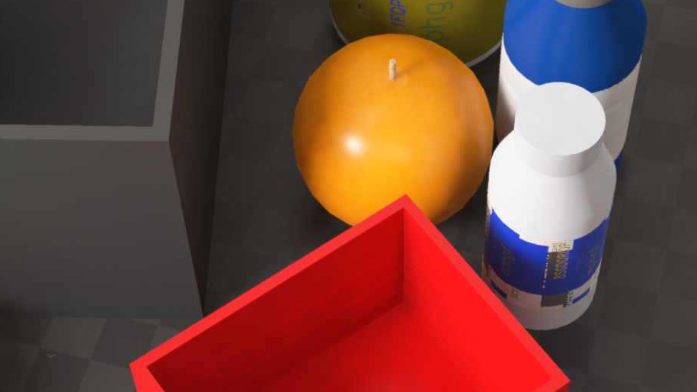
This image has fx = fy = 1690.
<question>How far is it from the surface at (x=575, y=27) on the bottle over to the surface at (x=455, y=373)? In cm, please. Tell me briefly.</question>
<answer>I'd say 13.6 cm.</answer>
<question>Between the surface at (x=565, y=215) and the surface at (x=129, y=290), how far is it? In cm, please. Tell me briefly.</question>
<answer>Looks like 16.7 cm.</answer>
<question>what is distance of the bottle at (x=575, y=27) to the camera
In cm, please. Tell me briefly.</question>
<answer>About 59.7 cm from the camera.</answer>
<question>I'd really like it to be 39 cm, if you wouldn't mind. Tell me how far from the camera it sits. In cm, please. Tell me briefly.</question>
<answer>Close to 59.7 cm.</answer>
